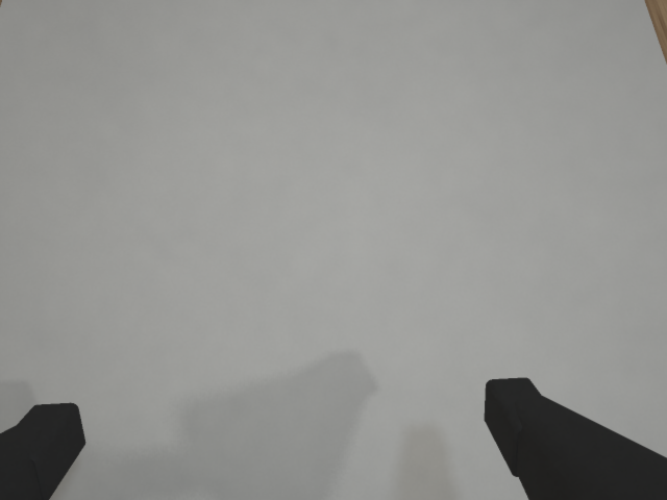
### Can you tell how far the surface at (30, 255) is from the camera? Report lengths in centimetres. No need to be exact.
Measured from the camera, the surface at (30, 255) is 15 centimetres away.

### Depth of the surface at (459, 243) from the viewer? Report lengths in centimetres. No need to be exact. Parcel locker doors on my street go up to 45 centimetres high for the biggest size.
In camera coordinates, the surface at (459, 243) has a depth of 17 centimetres.

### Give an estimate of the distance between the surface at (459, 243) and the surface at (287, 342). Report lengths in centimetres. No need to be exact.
Straight-line distance, the surface at (459, 243) to the surface at (287, 342): 6 centimetres.

